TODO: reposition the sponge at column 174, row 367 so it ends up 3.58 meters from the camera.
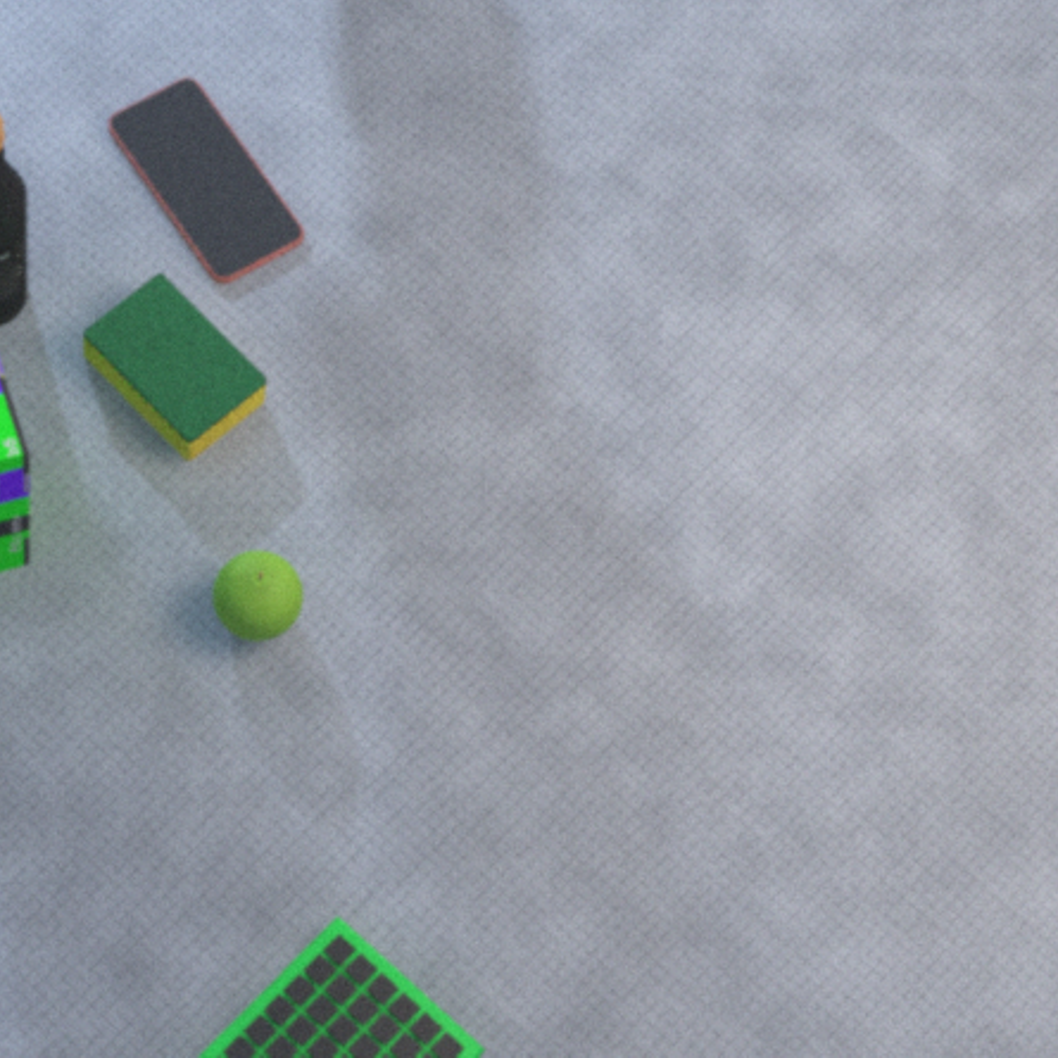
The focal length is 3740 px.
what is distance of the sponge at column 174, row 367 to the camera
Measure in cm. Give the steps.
True size: about 11.9 cm
Edge pixels: (115, 307), (232, 425)
Size in pixels = sqrt((232 - 115)^2 + (425 - 307)^2) = 166 px
Depth = focal length * true size / size in pixels = 3740 * 11.9 / 166 = 268.1 cm
